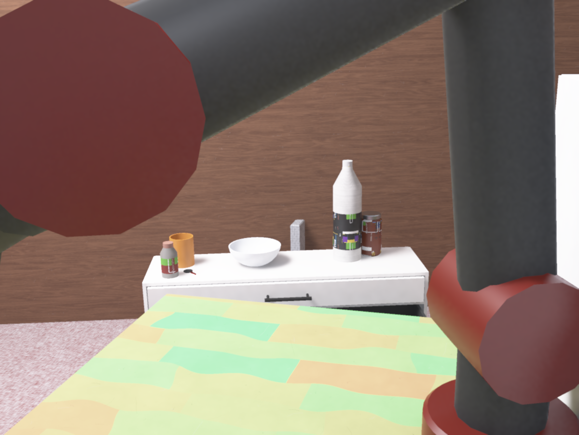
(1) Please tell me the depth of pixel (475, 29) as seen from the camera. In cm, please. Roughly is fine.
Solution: 44 cm.
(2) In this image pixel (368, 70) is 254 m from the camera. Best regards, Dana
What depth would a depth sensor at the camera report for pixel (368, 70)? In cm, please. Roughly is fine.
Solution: 254 m can't be right. It looks like about 254 cm.
